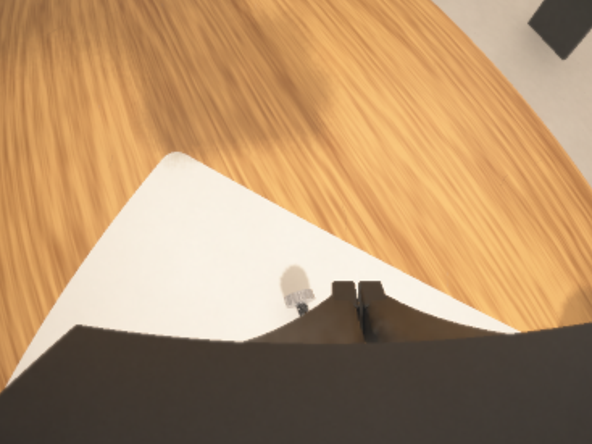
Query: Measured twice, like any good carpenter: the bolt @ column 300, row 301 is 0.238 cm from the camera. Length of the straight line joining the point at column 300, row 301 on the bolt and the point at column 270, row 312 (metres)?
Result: around 0.025 meters
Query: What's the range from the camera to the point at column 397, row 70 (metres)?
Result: around 0.373 meters
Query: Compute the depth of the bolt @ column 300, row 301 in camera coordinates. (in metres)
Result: 0.238 cm can't be right. It looks like about 0.238 meters.
